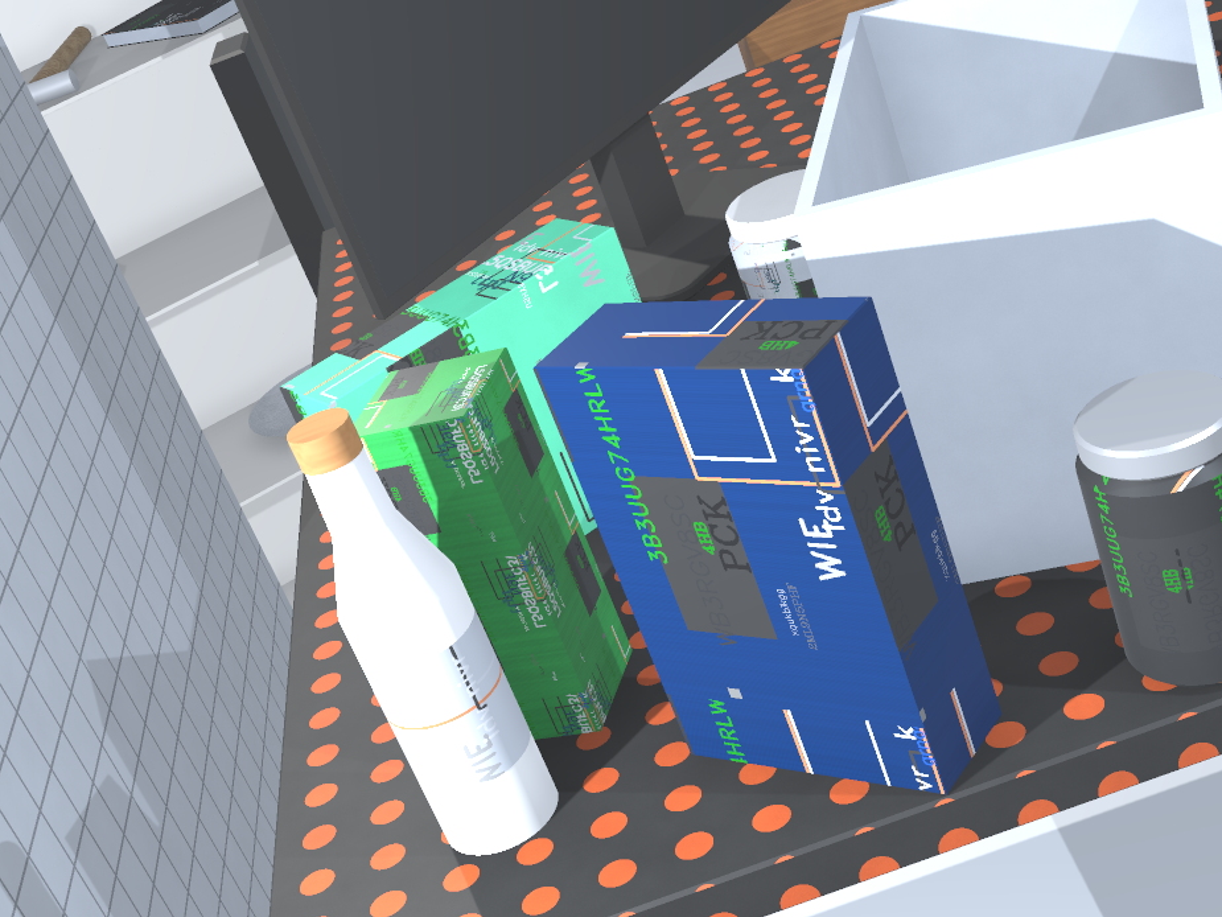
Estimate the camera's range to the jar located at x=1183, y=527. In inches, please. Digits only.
33.2

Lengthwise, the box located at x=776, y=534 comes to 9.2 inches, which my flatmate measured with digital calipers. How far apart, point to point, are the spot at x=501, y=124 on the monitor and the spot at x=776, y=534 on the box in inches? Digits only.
25.9

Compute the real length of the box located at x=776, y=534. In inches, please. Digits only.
9.2

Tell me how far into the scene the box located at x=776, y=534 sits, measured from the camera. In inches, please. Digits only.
33.6

